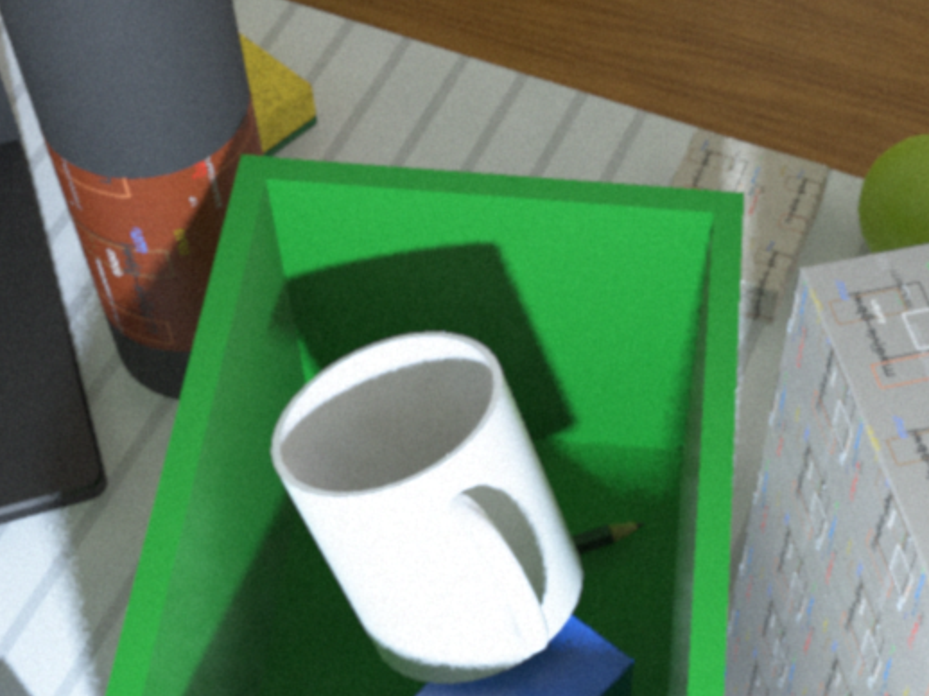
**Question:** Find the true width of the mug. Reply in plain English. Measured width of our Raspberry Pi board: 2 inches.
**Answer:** My estimate is 3.3 inches.

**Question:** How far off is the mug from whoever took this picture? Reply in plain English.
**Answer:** It's roughly 23.1 inches from the lens.

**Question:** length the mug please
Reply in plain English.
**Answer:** I'd say 5.2 inches.

